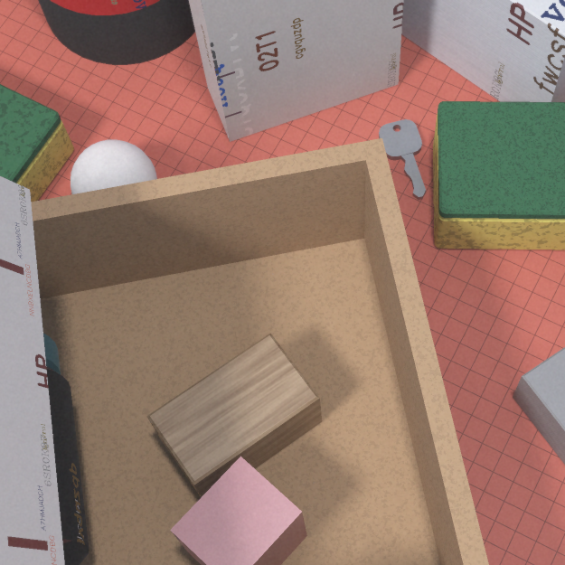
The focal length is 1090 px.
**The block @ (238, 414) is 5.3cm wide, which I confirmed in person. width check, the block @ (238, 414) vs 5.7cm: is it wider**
nope

